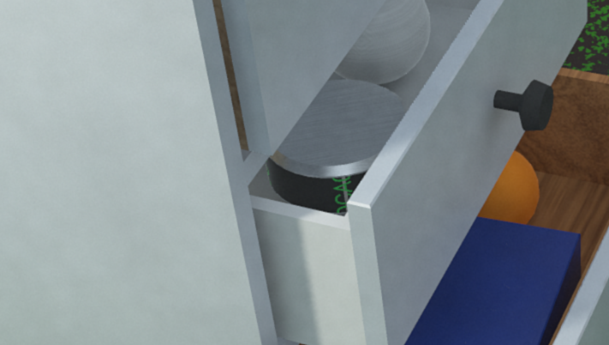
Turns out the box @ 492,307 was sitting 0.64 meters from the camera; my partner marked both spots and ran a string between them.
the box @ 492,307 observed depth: 0.64 meters
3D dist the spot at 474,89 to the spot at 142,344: 0.17 meters
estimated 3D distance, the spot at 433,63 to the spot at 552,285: 0.13 meters
